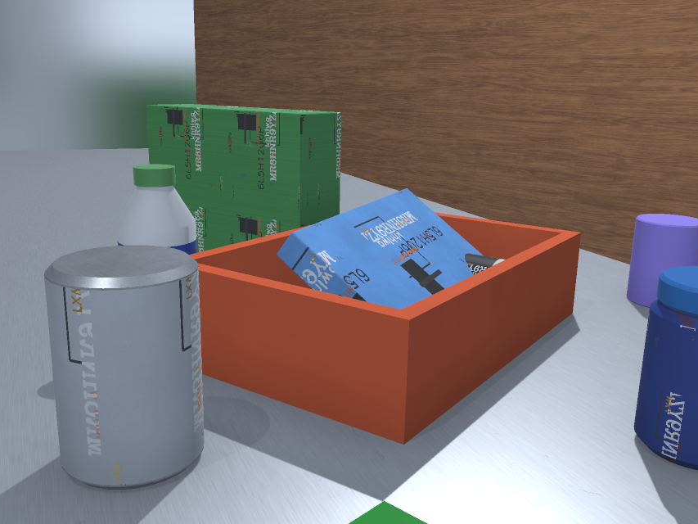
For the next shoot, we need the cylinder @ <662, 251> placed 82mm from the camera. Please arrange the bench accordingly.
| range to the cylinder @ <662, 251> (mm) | 645 |
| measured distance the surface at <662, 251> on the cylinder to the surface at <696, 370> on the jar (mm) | 305 |
